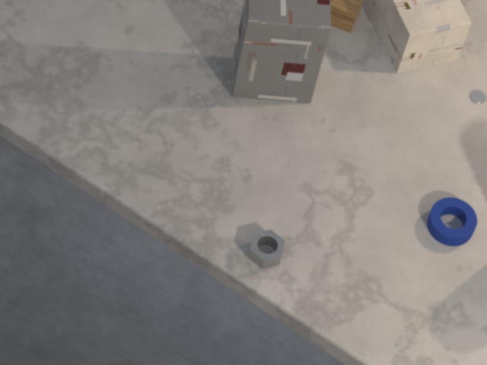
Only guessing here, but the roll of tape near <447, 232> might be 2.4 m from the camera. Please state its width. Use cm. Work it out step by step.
Distance ≈ 193.5 cm
Opposite edges: (430, 212), (473, 231)
Apparent size = √((473 − 430)² + (231 − 212)²) = 47 px
Focal length ≈ 1600 px
Physical size = distance × apparent size ÷ focal length = 193.5 × 47 ÷ 1600 = 5.7 cm
